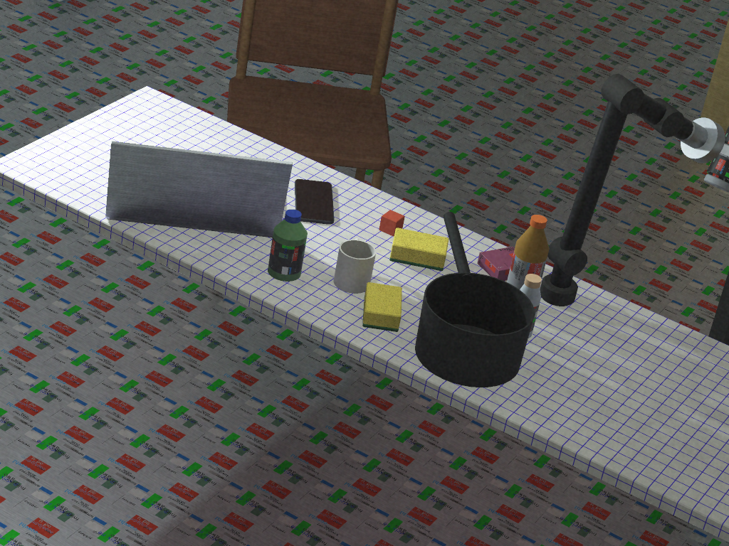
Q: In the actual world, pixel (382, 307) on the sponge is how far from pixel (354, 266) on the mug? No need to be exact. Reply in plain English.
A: Measured in 3D, the distance from pixel (382, 307) on the sponge to pixel (354, 266) on the mug is 11 centimetres.
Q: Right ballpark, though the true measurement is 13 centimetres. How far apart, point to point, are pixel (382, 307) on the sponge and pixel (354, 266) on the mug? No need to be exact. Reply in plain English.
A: Pixel (382, 307) on the sponge and pixel (354, 266) on the mug are 13 centimetres apart.
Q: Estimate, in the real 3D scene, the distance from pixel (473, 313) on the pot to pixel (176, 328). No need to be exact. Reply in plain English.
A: The Euclidean distance from pixel (473, 313) on the pot to pixel (176, 328) measures 191 centimetres.
